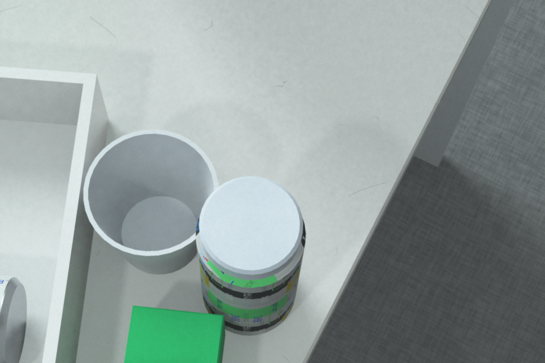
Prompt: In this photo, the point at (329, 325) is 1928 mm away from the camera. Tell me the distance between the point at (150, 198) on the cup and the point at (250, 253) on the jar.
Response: roughly 238 mm

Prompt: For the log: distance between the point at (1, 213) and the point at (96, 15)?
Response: roughly 224 mm

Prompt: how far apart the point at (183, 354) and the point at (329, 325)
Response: roughly 1043 mm

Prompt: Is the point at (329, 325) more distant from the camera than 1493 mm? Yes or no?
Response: yes

